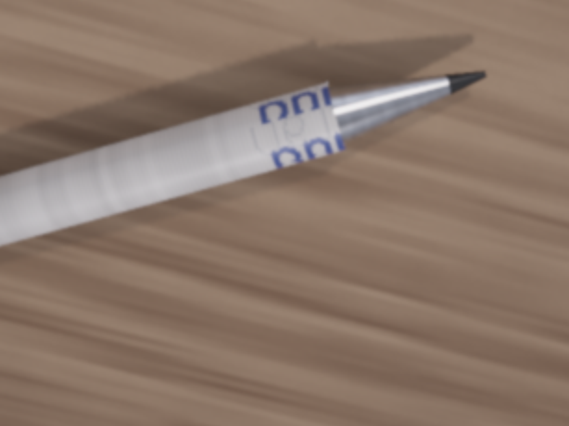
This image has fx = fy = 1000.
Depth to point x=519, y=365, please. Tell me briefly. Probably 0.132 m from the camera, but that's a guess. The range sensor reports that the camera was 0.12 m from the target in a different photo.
That's 0.172 m.

